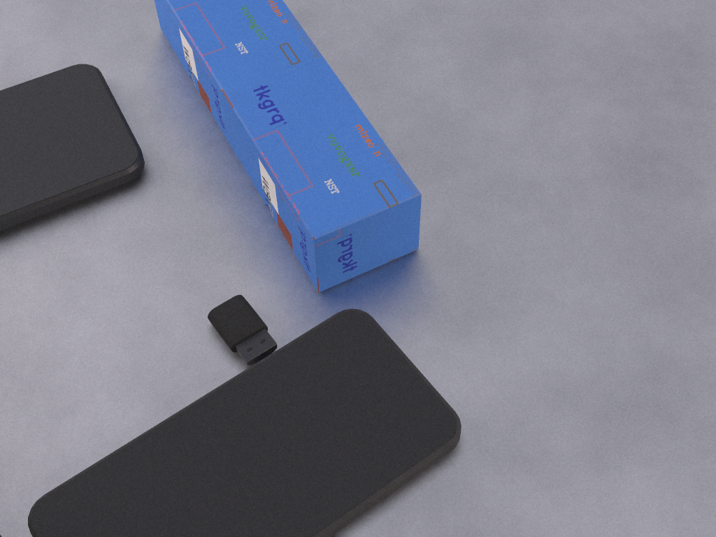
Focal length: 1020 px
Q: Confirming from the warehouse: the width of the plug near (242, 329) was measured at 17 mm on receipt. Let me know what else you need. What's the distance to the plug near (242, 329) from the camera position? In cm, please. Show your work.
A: Actual size ~ 1.7 cm (your figure)
Opposite edges: (226, 343), (260, 317)
Apparent size = sqrt((260 - 226)**2 + (343 - 317)**2) = 43 px
Distance = focal length * actual size / apparent size = 1020 * 1.7 / 43 = 40.3 cm
